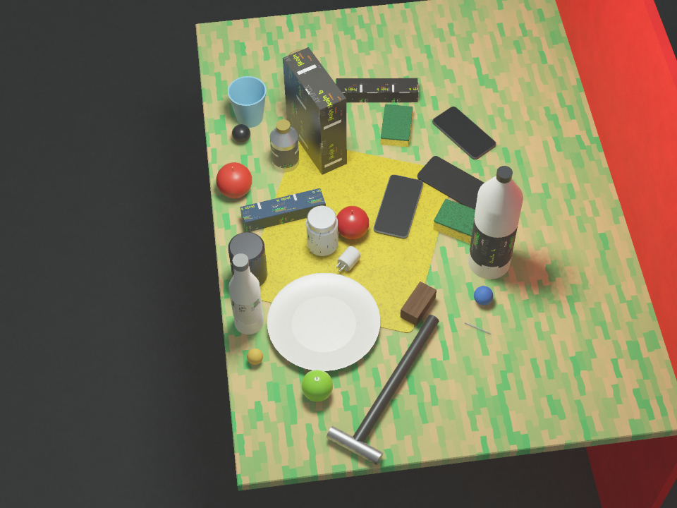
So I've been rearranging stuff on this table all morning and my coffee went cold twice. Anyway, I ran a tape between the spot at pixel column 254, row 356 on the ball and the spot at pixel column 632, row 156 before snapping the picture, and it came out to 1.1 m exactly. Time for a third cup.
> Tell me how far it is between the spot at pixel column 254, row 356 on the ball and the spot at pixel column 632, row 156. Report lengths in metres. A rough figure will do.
1.1 m
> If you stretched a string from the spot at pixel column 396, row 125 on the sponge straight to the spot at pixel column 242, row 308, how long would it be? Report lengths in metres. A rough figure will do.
0.8 m
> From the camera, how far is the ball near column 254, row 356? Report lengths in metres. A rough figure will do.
3 m
